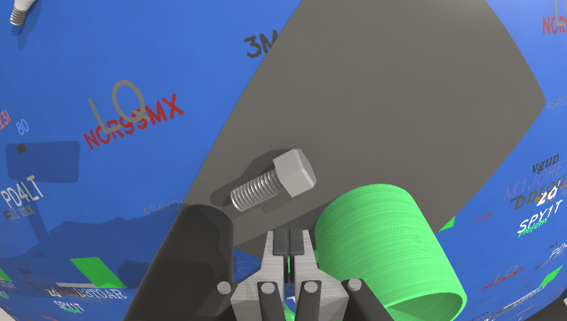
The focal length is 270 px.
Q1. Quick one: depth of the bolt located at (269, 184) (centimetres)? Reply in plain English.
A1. It's about 16.3 cm away.

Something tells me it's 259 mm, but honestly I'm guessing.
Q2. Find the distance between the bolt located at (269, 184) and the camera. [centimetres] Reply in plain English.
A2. The camera is 16.3 cm from the bolt located at (269, 184).

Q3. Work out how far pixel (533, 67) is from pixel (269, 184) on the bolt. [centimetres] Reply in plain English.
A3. 22 cm

